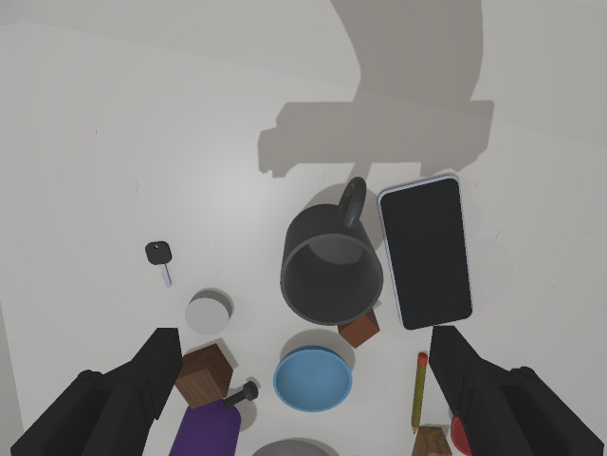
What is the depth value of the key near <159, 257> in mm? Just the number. 336
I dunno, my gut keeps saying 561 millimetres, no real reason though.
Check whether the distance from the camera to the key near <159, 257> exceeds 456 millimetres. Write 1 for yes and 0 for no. 0
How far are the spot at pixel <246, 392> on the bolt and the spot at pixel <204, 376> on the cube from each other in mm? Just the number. 59
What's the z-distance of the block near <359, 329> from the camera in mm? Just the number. 324
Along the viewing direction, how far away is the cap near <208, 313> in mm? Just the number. 343
